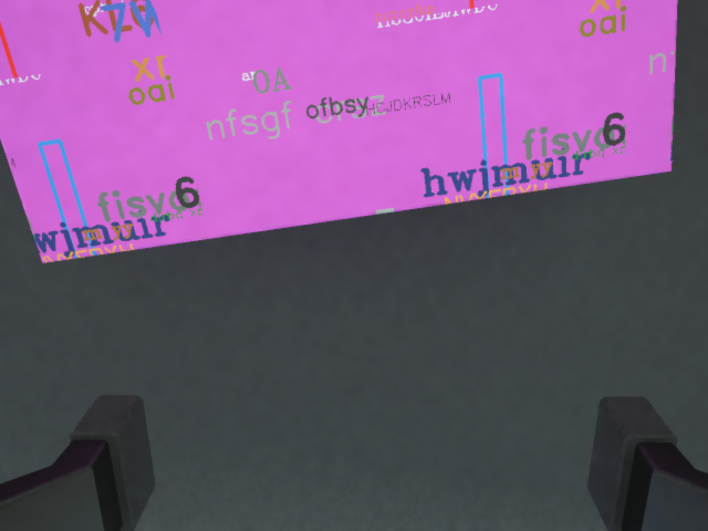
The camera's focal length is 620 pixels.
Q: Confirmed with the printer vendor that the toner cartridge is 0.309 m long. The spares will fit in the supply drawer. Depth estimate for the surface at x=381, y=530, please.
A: Approximately 0.246 m.
